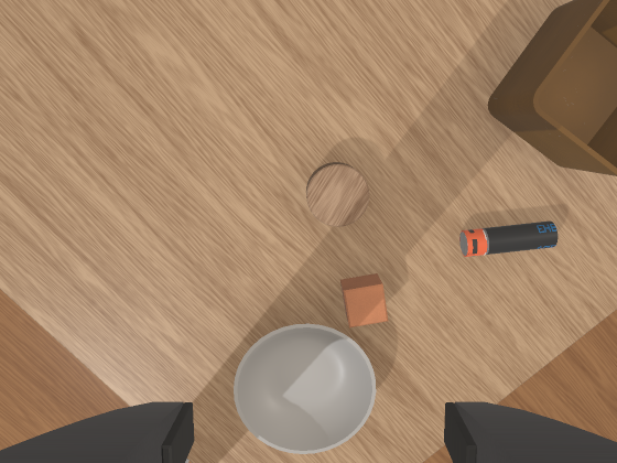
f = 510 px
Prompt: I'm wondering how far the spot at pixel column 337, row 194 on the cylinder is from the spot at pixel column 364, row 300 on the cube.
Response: 3.2 inches

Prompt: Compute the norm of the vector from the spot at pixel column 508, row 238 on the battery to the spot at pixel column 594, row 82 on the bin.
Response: 5.3 inches

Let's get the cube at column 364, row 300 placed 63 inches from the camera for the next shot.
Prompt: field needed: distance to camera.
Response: 15.2 inches

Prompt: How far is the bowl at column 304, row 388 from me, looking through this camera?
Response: 16.9 inches

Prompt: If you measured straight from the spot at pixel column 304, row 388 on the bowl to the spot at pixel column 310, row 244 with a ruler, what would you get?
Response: 4.9 inches

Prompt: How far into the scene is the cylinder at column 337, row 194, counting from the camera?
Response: 14.9 inches

